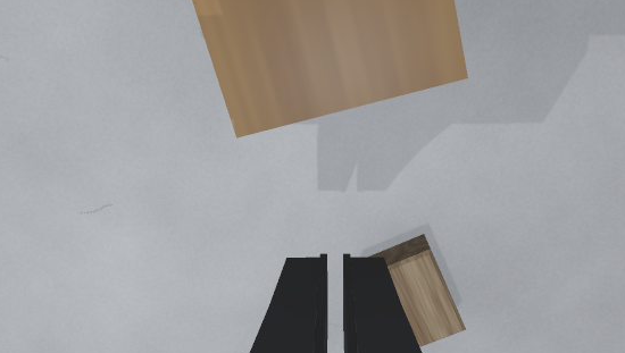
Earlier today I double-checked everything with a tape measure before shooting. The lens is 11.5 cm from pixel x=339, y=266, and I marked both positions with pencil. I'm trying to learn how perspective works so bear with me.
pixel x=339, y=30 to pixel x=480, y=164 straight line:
5.5 cm
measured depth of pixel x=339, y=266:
11.5 cm
